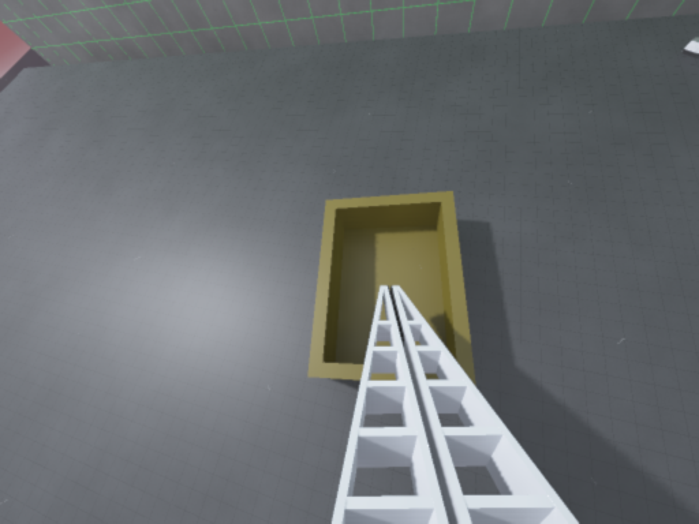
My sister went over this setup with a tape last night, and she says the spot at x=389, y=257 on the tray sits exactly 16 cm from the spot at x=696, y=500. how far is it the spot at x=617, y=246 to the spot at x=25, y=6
roughly 69 cm
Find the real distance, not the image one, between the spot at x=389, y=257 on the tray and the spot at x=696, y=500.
16 cm
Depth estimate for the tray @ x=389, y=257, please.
roughly 16.7 cm
